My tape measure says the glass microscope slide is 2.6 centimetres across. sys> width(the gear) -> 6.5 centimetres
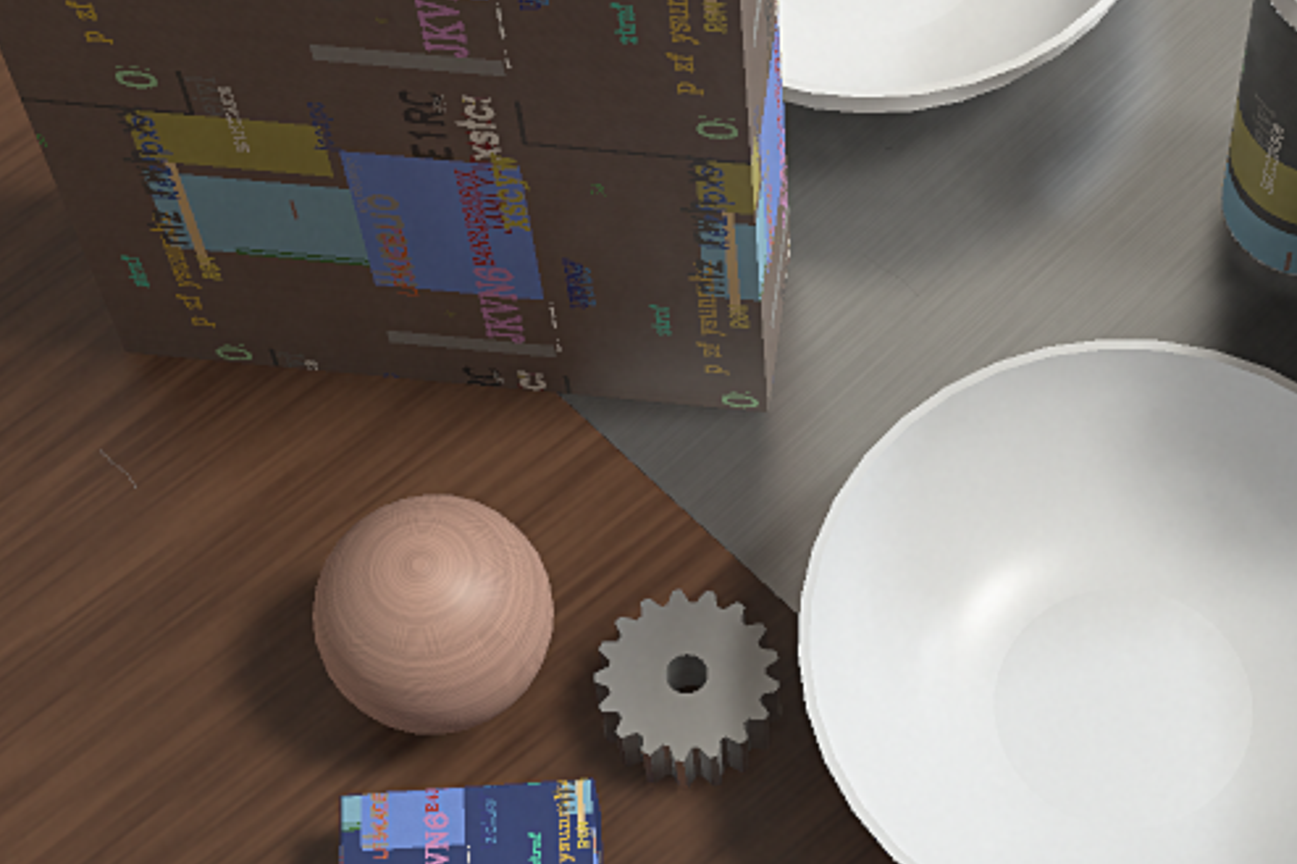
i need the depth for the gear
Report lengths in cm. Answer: about 125.2 centimeters
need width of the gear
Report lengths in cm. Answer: 6.5 centimeters
